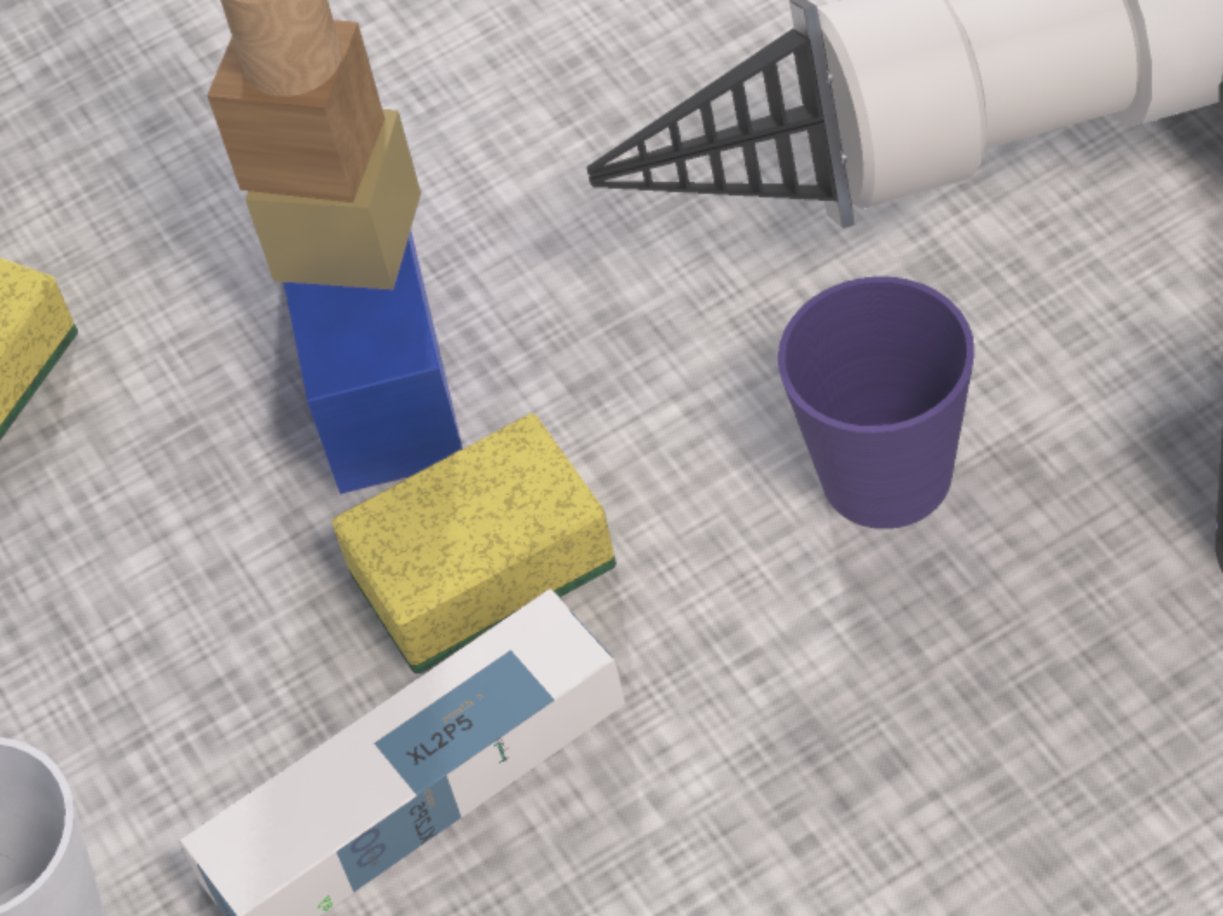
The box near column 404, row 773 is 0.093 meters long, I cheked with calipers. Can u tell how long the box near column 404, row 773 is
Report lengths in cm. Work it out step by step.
Actual span = 9.3 cm, as given
There's nothing to calculate: the length is 9.3 cm.
